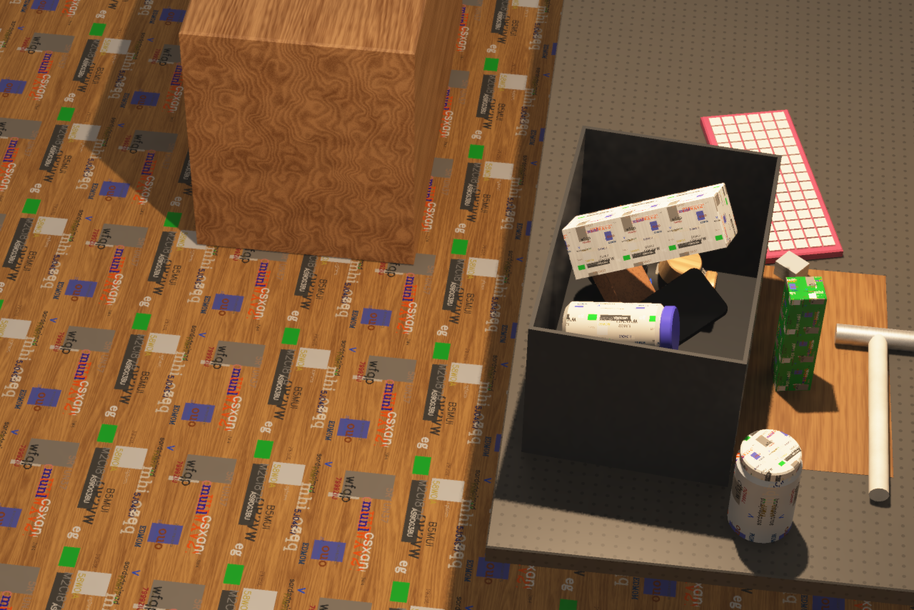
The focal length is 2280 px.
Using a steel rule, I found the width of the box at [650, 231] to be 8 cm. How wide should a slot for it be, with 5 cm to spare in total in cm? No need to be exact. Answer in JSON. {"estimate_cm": 13}
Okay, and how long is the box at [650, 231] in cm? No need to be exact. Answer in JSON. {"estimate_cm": 22}
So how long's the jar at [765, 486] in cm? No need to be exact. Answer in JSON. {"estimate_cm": 15}
